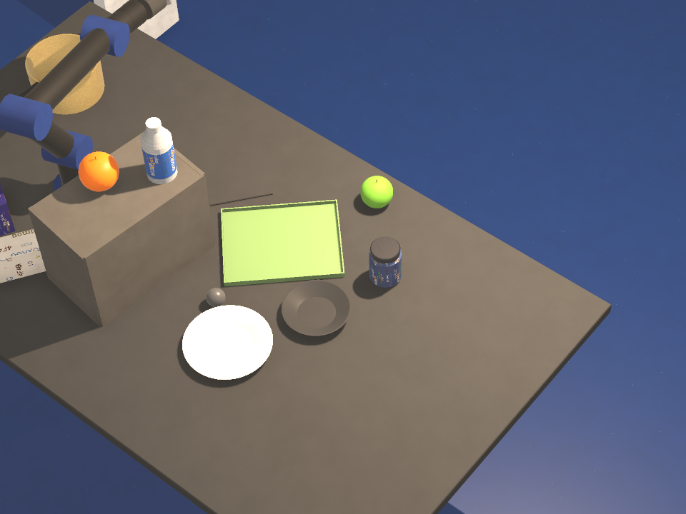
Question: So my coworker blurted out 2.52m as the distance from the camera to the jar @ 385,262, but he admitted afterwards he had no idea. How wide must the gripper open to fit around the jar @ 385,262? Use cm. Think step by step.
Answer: Depth ≈ 311.5 cm
Edge pixels: (369, 261), (401, 261)
Size in the image = 401 - 369 = 32 px
Focal length ≈ 1520 px
Physical size = depth · size in the image / focal length = 311.5 · 32 / 1520 = 6.6 cm
